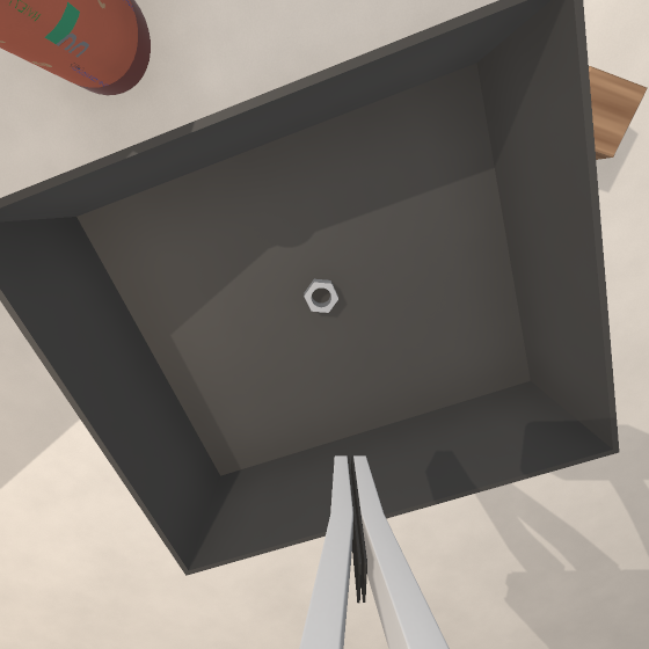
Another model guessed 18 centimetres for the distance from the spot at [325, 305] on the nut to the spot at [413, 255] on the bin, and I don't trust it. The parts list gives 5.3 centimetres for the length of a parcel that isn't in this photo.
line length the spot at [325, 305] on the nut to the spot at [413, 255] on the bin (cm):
6.5
